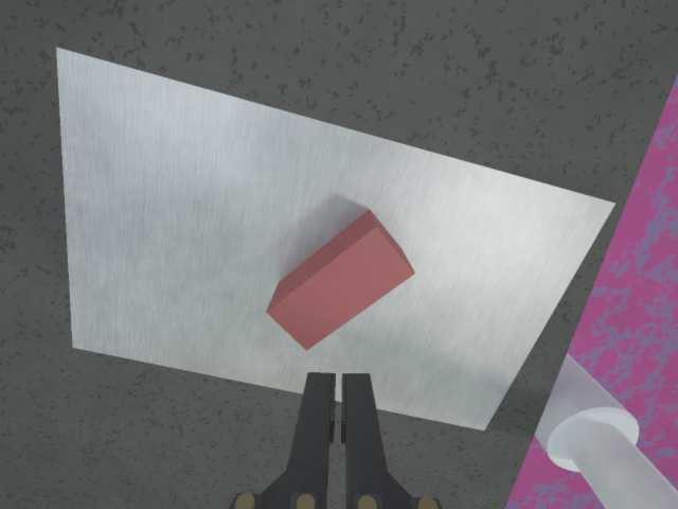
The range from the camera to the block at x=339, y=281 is 21.9 centimetres.
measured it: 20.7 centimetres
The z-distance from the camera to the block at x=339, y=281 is 20.7 centimetres.
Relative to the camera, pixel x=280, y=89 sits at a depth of 21 centimetres.
